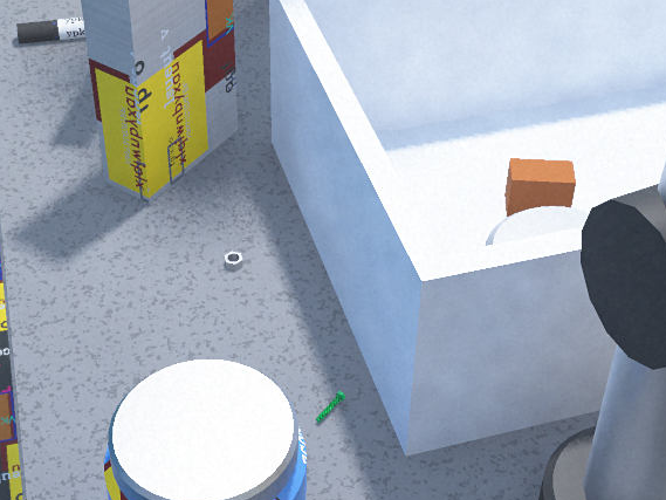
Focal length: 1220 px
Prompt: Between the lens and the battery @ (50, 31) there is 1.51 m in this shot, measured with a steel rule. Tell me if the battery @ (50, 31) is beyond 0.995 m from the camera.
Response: Yes

